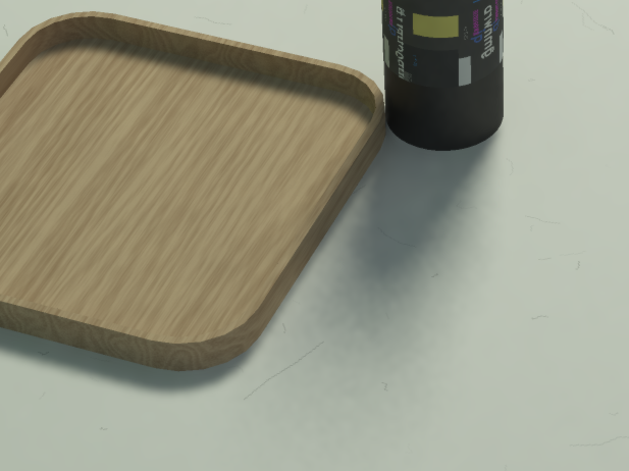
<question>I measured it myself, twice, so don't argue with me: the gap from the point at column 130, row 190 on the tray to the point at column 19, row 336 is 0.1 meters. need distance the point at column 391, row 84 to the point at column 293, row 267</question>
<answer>Roughly 0.11 meters.</answer>
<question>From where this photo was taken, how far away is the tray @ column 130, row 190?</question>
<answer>Roughly 1.31 meters.</answer>
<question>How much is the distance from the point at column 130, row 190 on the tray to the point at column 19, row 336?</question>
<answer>0.1 meters.</answer>
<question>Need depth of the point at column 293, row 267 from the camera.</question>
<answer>Roughly 1.26 meters.</answer>
